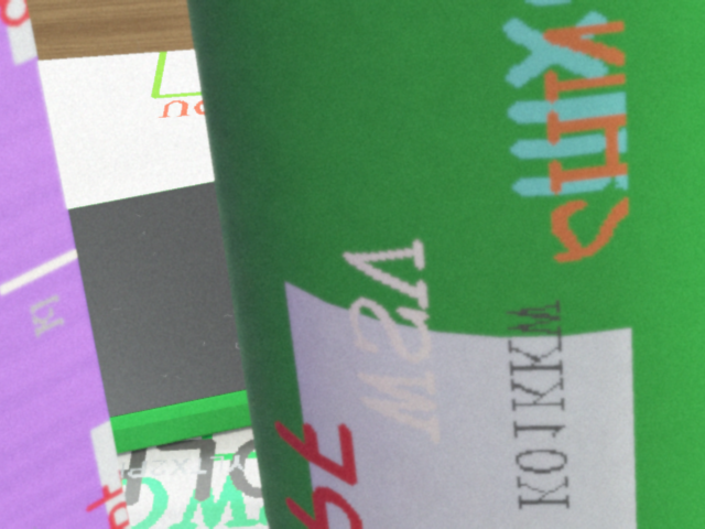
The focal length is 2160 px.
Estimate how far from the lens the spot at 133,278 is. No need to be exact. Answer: Approximately 43 cm.
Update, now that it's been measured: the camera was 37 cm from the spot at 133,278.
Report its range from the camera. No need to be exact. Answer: No need to estimate: it's 37 cm.
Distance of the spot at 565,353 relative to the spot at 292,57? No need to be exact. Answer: 4 cm
